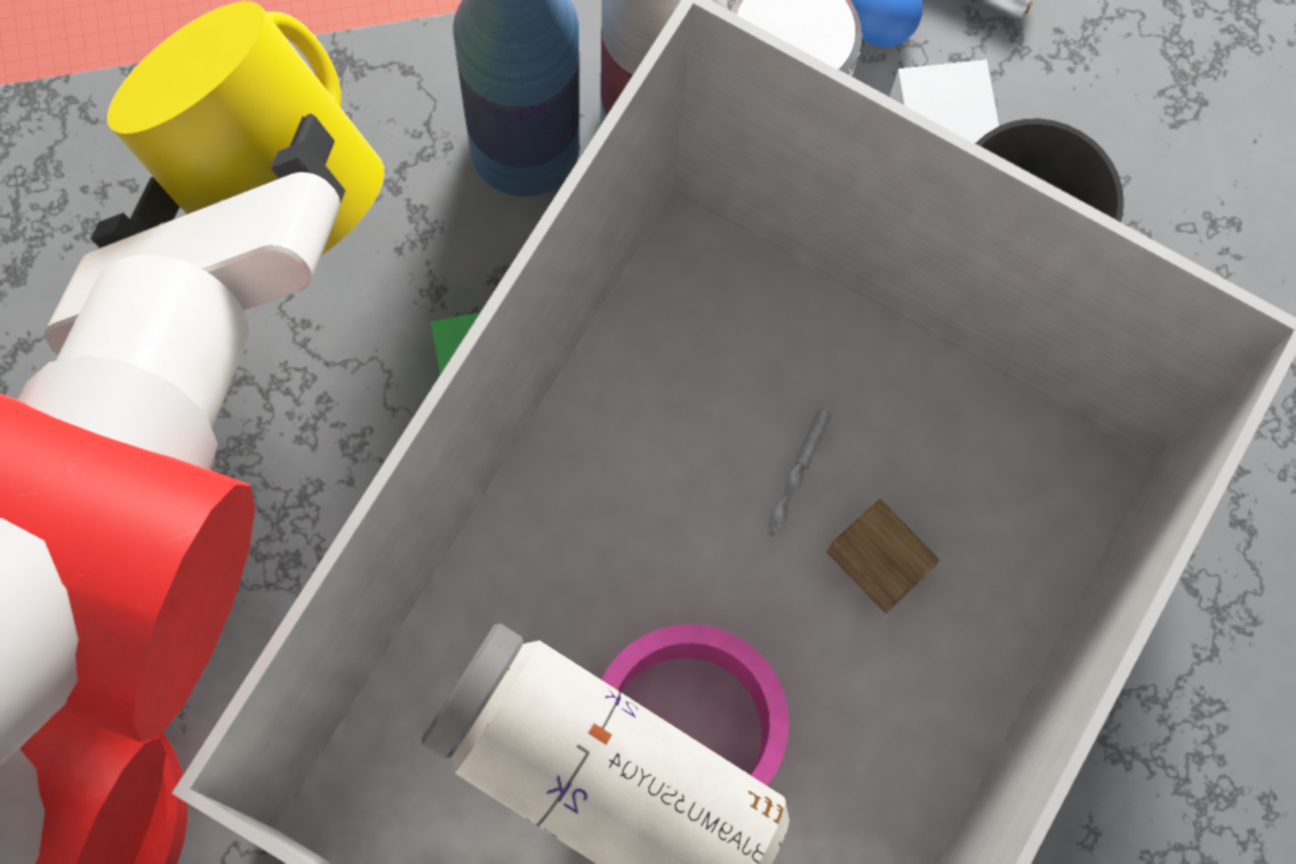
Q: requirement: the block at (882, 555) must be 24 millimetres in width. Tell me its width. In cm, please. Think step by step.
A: Depth ≈ 100.3 cm
Edges: (852, 524), (913, 587)
Apparent size = sqrt((913 - 852)^2 + (587 - 524)^2) = 88 px
Focal length ≈ 2010 px
Actual size = depth * apparent size / focal length = 100.3 * 88 / 2010 = 4.4 cm
